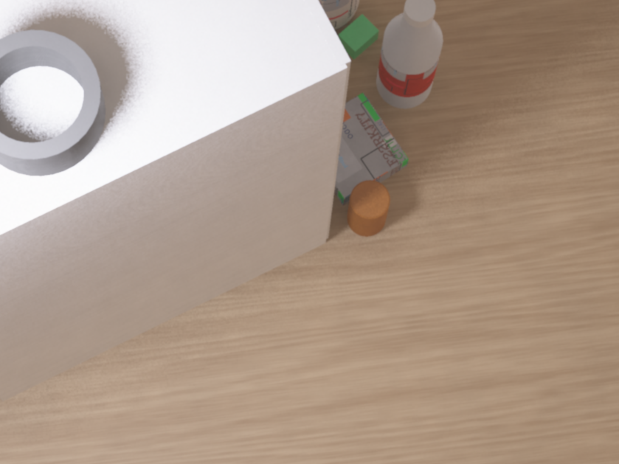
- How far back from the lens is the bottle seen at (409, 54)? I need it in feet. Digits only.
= 6.5
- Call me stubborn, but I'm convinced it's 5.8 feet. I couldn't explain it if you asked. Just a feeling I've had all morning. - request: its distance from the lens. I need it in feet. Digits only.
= 6.5
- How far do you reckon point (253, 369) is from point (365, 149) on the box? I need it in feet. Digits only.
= 0.9
